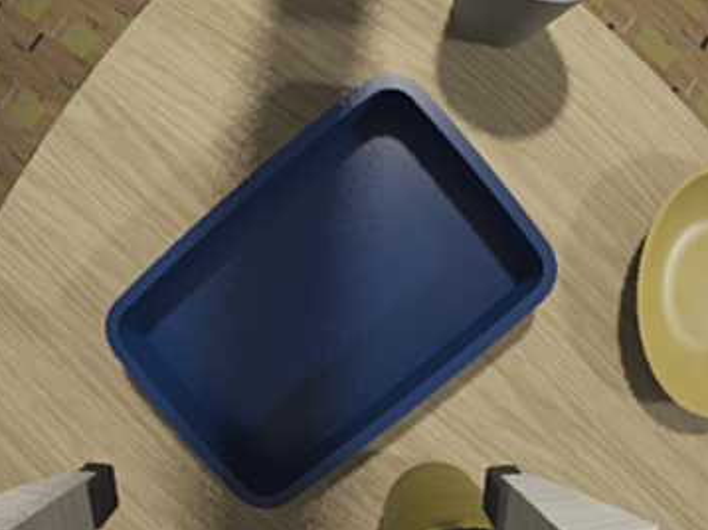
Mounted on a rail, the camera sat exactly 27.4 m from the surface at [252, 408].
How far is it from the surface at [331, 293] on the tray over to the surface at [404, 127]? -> 9.8 cm.
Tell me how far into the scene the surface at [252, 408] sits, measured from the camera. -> Roughly 27.4 cm. The 27.4 m figure must have the wrong number or unit.
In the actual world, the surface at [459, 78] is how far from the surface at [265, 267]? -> 15.1 cm.
